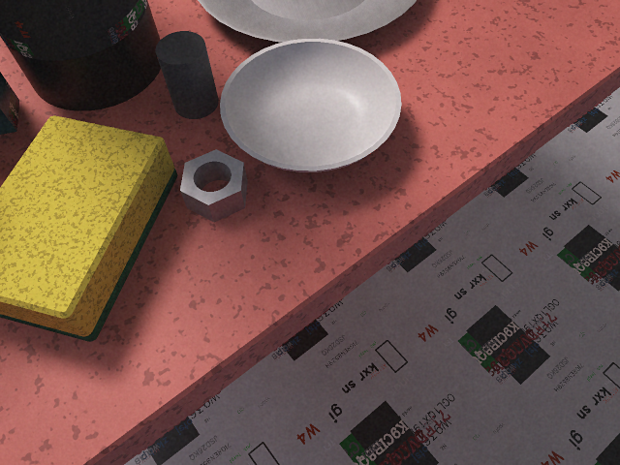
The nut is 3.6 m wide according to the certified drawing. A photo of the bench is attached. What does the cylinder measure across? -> 2.6cm
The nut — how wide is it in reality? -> Roughly 3.6cm. The 3.6 m figure must have the wrong number or unit.
